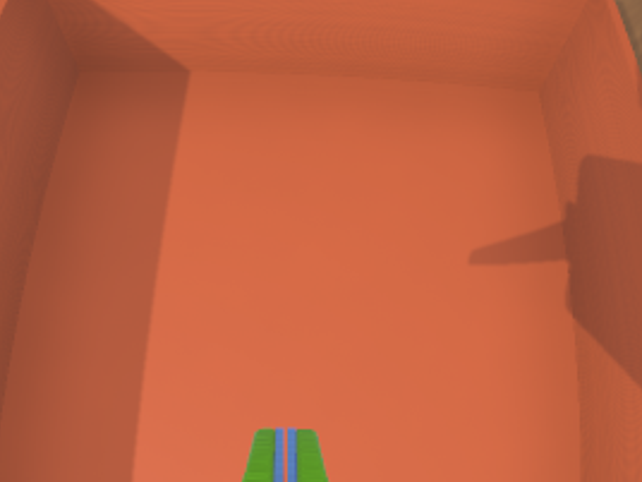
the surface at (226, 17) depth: 9.1 in
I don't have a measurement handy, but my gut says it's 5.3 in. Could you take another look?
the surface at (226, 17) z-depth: 9.1 in
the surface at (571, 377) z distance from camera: 8.5 in
